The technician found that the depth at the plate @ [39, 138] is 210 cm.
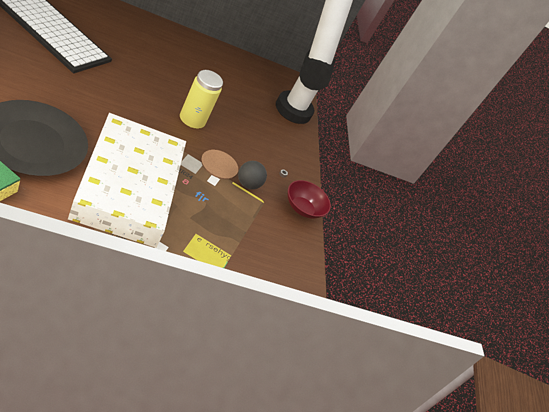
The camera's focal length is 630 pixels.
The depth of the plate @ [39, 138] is 210 cm.
